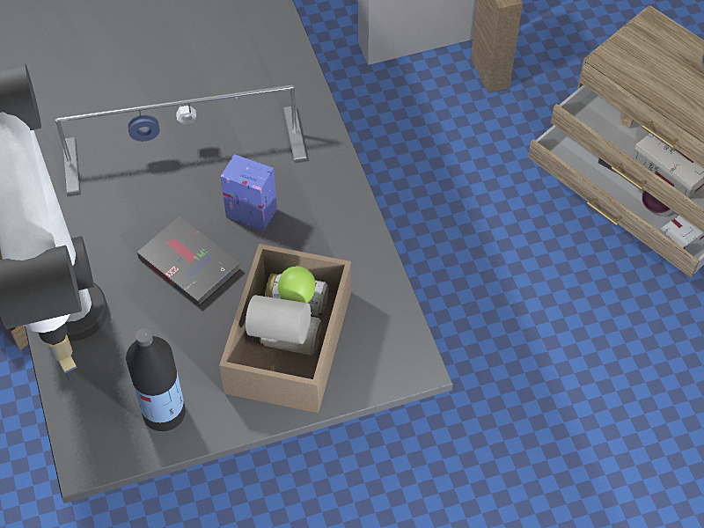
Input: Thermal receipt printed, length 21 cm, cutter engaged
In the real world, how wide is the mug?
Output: Probably around 8 cm.
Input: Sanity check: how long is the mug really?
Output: Roughly 13 cm at its longest.
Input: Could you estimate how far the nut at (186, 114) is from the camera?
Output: Approximately 290 cm.
